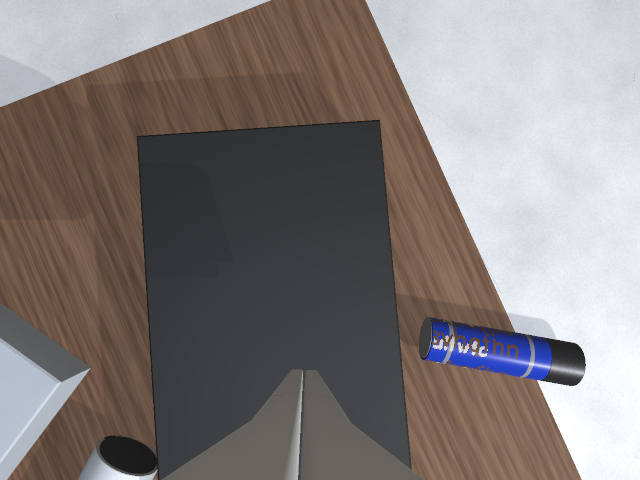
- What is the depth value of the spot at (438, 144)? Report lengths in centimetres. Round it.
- About 20 centimeters.
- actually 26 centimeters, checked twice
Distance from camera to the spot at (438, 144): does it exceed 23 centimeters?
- yes
